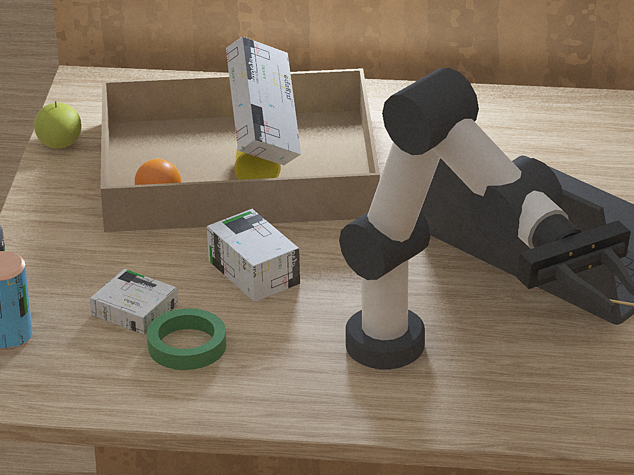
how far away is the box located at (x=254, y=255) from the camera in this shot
Around 330 cm.
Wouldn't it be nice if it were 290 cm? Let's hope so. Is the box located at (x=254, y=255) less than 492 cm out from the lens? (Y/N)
Y.
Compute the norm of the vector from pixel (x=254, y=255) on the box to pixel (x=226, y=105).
Around 46 cm.
